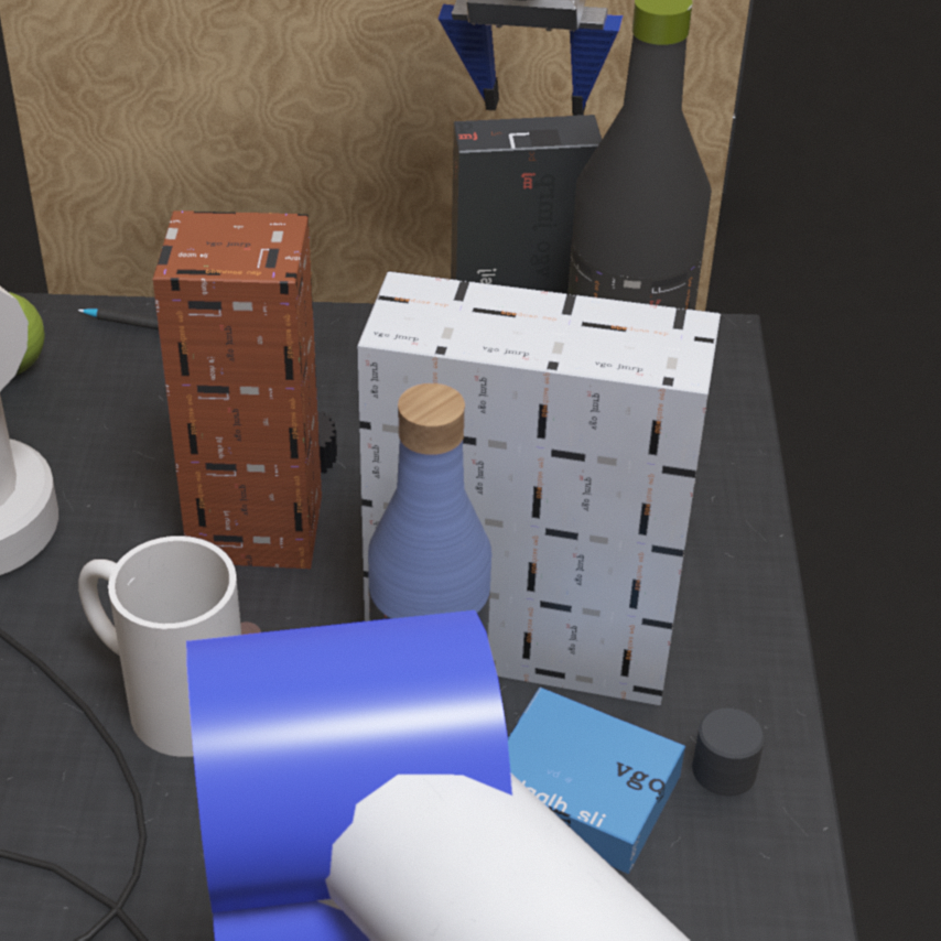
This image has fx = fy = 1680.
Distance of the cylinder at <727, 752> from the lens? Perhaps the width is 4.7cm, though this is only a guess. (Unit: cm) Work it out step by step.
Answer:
Physical size ≈ 3.2 cm
Edge pixels: (695, 746), (760, 757)
Size in the image = √((760 - 695)² + (757 - 746)²) = 66 px
Depth = focal length · physical size / size in the image = 1680 · 3.2 / 66 = 81.5 cm
